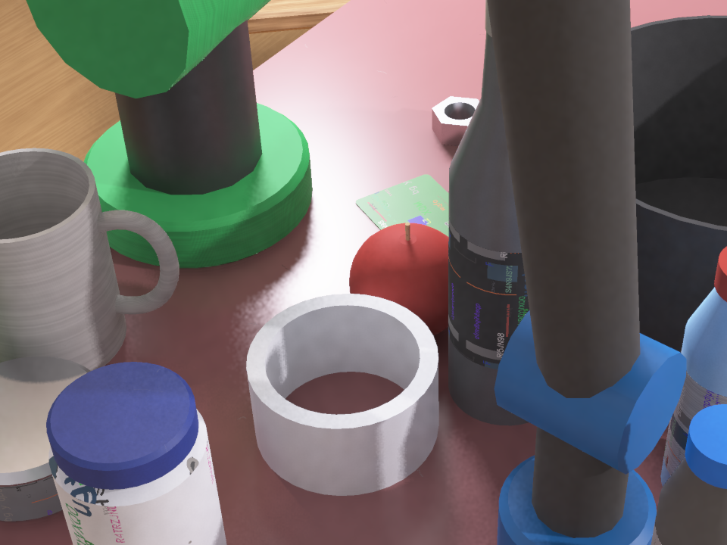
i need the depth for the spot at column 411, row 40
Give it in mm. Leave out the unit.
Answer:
951
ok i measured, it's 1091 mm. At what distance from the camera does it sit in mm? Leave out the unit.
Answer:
1091
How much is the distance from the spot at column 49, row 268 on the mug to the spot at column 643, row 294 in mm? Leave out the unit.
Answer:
338
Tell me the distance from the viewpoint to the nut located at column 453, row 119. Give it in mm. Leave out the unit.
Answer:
965
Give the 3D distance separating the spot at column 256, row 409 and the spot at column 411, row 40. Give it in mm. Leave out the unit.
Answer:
470
